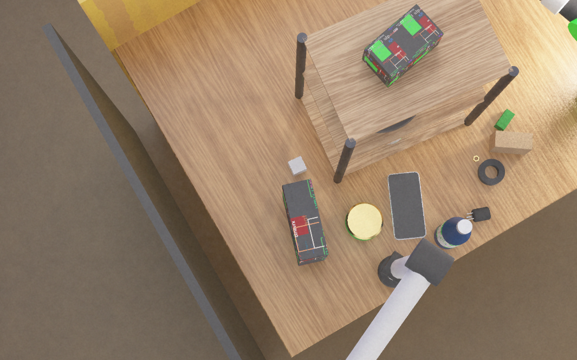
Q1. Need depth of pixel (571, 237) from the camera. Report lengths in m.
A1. ~3.14 m.

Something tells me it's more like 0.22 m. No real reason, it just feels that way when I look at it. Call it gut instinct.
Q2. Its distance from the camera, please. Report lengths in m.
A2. ~3.14 m.

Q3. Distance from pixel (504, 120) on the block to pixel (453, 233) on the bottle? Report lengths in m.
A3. ~0.34 m.

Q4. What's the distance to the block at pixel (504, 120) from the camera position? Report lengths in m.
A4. ~2.28 m.

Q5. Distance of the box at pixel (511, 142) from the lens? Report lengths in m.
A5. ~2.23 m.

